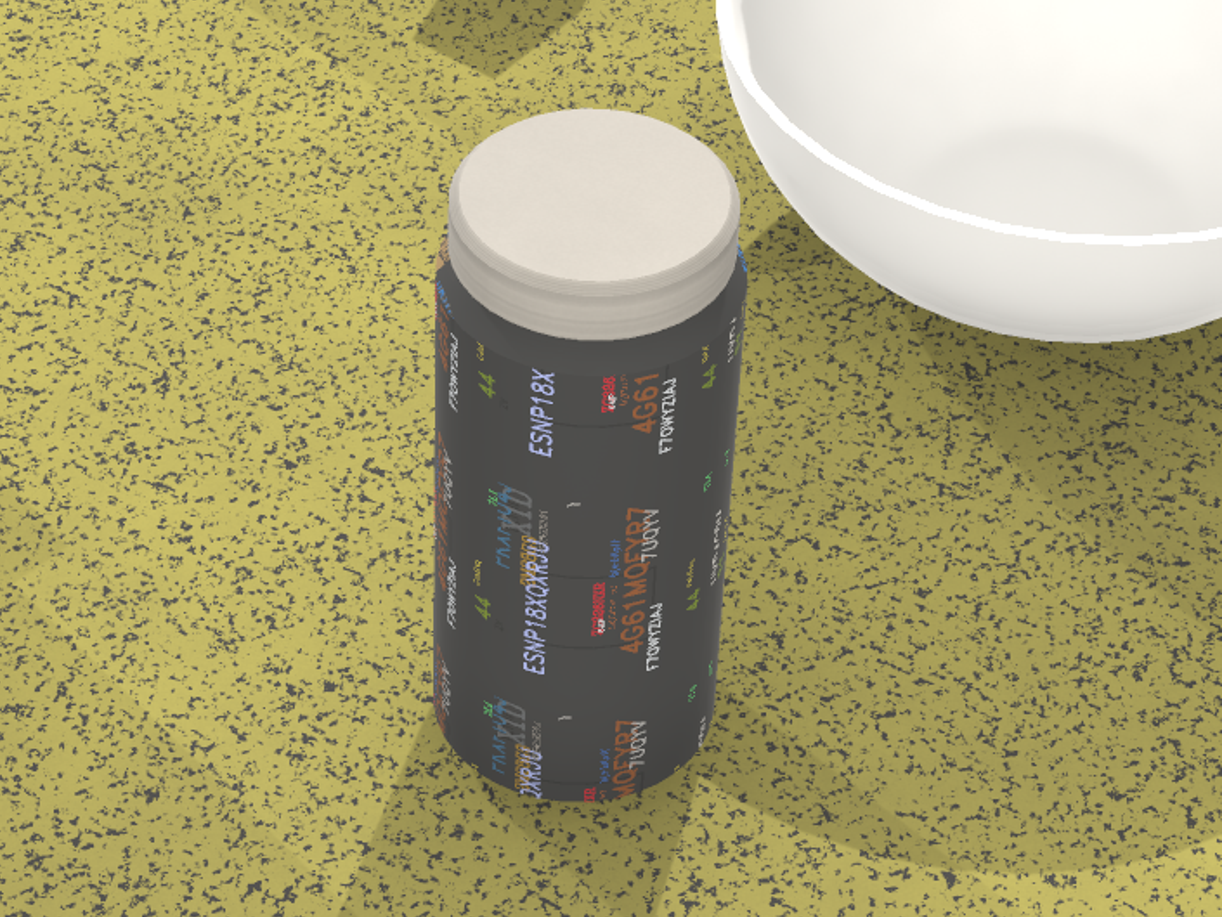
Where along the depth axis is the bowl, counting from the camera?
1001 mm
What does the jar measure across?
59 mm
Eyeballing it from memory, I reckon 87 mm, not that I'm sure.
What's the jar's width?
59 mm
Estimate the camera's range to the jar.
756 mm
